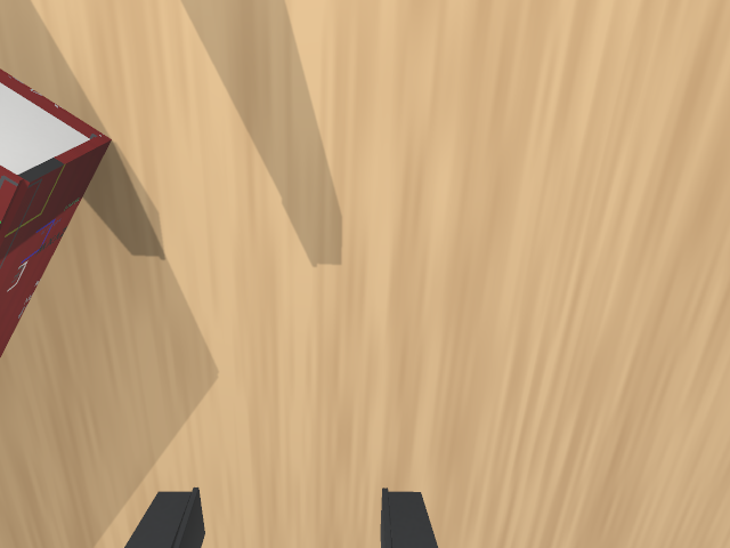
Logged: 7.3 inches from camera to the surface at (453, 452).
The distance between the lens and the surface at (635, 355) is 6.6 inches.
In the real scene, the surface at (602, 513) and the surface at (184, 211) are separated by 6.8 inches, point to point.
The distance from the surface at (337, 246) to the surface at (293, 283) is 0.7 inches.
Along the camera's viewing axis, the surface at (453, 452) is 7.3 inches out.
